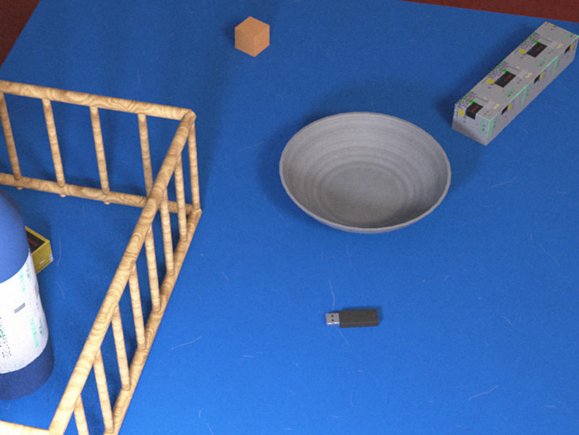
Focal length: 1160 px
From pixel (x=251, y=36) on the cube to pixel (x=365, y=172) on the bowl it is 24 cm.
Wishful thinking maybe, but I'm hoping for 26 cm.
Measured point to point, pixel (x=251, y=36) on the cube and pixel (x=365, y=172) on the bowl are 24 cm apart.
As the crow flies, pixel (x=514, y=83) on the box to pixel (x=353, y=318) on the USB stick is 36 cm.
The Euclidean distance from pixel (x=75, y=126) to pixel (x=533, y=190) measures 50 cm.
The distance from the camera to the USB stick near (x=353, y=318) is 108 cm.
